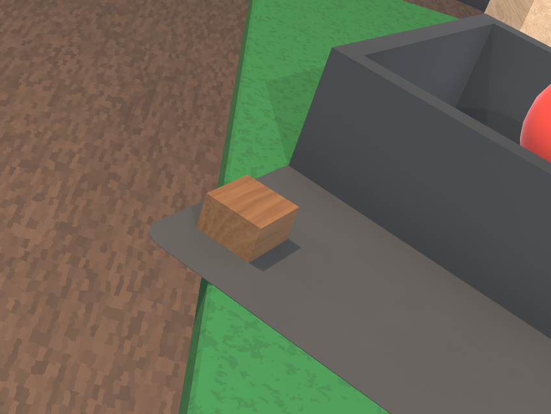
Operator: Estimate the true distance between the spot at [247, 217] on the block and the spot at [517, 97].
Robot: ~11.2 inches
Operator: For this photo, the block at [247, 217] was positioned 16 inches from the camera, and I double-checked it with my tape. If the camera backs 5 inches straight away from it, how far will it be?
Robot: 21 inches
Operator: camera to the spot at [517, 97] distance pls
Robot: ~23.7 inches
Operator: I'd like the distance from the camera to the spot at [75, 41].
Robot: ~77.8 inches
